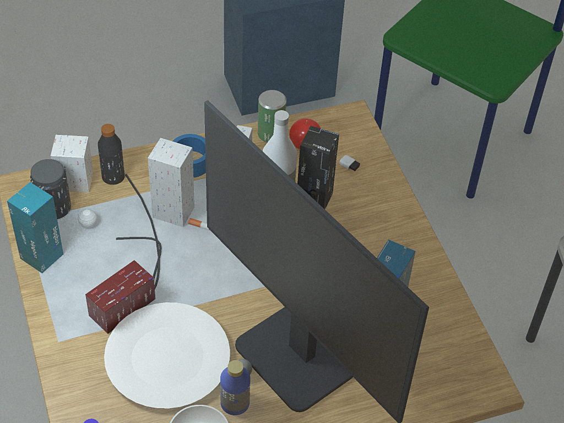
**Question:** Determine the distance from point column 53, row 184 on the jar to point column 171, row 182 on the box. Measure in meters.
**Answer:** 0.26

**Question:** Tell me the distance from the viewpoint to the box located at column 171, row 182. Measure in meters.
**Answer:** 2.44

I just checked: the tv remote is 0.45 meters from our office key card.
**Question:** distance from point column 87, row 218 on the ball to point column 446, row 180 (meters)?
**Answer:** 1.57

